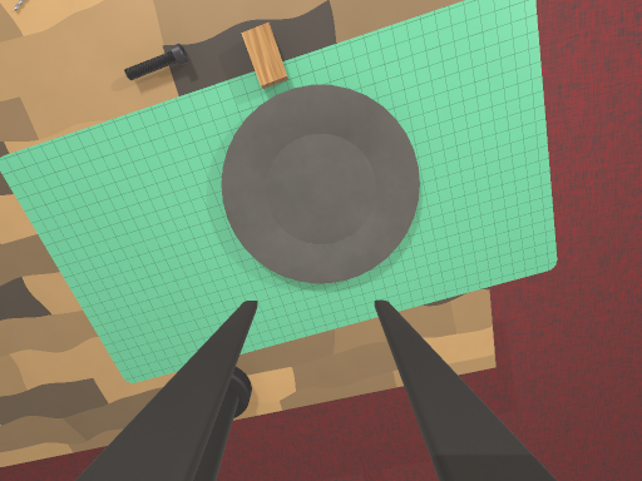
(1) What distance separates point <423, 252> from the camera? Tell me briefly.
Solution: Depth: 41.7 centimeters.
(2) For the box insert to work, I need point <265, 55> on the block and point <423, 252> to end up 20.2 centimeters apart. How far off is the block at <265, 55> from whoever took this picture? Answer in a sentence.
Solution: That's 32.8 centimeters.
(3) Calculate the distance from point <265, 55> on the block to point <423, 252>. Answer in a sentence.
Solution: That's roughly 29.7 centimeters.
